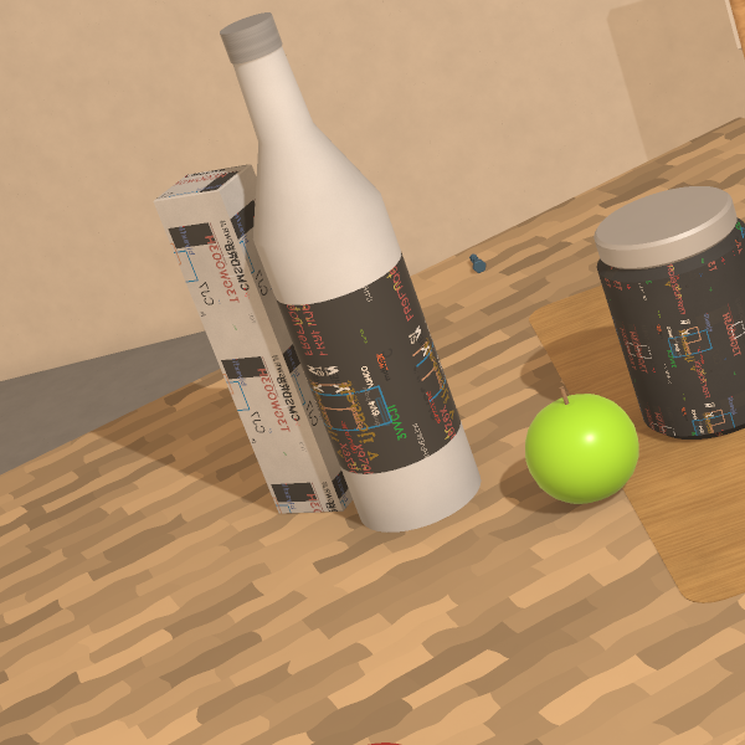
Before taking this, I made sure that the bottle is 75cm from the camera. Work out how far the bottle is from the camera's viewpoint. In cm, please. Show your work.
Depth: about 75.0 cm (as stated)
There's nothing to calculate: the depth is 75.0 cm.
